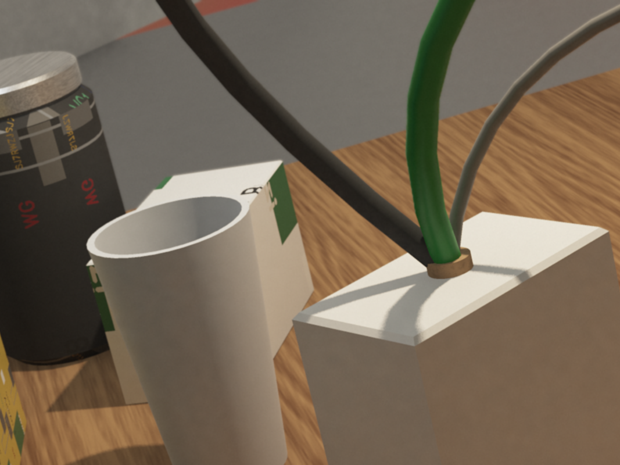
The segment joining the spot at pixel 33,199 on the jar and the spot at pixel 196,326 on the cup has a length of 202 millimeters.
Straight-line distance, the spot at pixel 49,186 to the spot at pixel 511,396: 352 millimeters.
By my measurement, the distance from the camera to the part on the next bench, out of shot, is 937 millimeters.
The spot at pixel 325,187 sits 1086 millimeters from the camera.
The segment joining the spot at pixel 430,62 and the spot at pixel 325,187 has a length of 537 millimeters.
